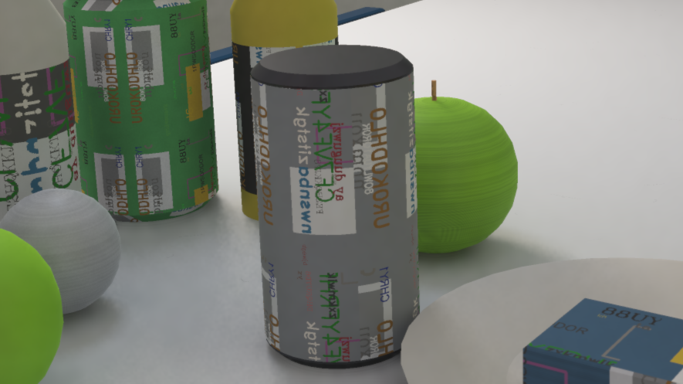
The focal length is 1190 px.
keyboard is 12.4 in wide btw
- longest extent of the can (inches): 5.2
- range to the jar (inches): 25.2
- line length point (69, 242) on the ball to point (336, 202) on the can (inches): 5.2
